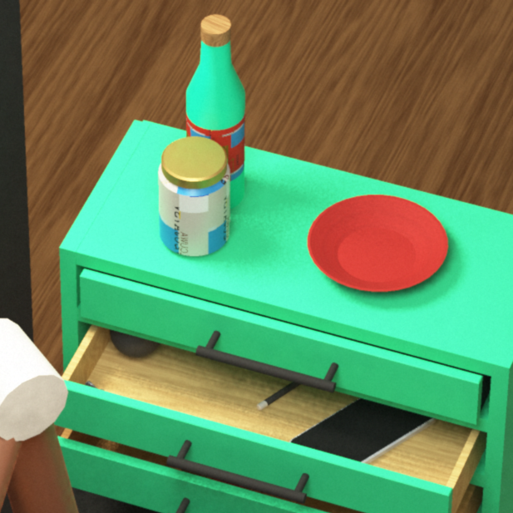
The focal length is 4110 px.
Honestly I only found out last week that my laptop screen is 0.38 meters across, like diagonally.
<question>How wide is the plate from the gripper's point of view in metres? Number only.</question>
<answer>0.14</answer>
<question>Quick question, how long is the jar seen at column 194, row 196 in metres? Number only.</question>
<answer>0.12</answer>
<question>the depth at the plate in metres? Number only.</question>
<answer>4.21</answer>
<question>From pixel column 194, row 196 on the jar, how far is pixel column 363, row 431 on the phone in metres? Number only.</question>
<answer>0.31</answer>
